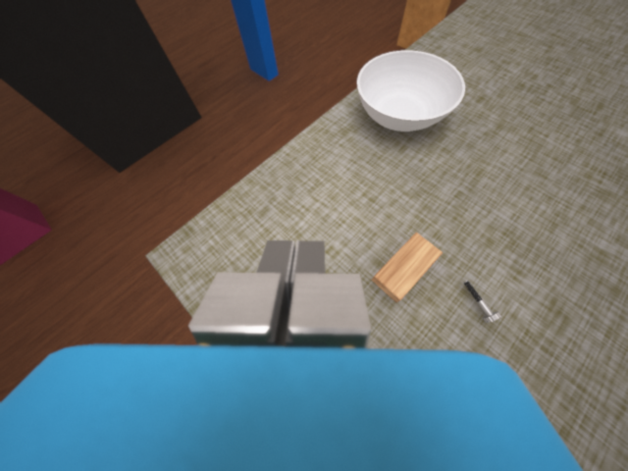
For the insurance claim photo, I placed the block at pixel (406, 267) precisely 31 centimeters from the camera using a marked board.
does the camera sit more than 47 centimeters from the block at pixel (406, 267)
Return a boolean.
false
